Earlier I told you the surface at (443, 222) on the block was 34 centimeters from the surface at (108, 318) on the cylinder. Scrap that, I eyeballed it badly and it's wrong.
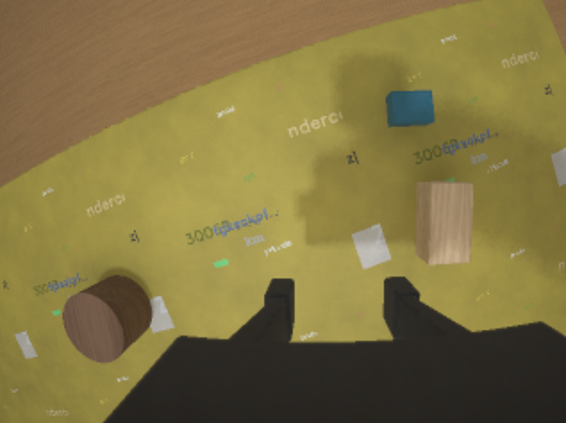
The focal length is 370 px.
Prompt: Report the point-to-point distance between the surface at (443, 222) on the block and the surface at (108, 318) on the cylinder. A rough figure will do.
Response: Roughly 23 centimeters in a straight line.

